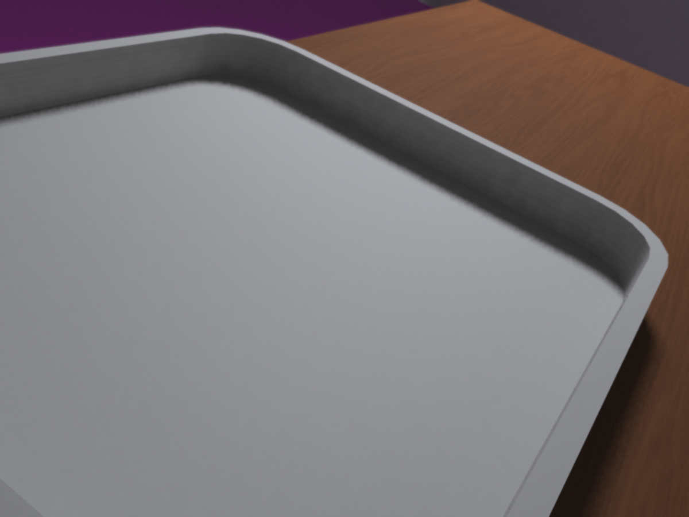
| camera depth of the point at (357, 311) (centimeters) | 22.9 |
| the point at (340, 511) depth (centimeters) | 16.4 |
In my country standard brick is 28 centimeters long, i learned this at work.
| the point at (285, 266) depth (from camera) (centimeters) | 23.9 |
